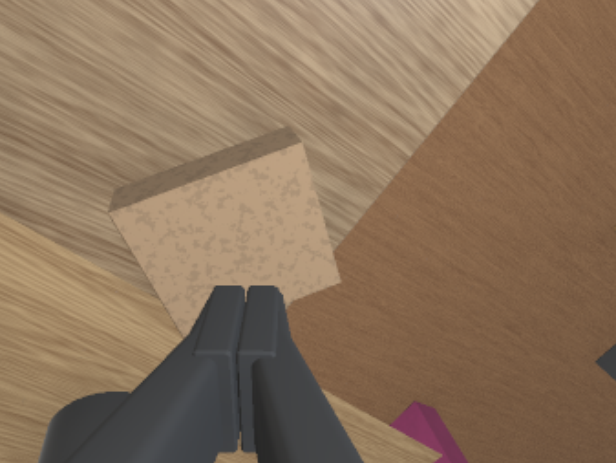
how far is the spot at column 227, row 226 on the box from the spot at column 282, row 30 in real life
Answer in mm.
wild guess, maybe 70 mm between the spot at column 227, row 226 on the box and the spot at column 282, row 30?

77

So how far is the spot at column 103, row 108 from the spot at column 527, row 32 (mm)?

1014

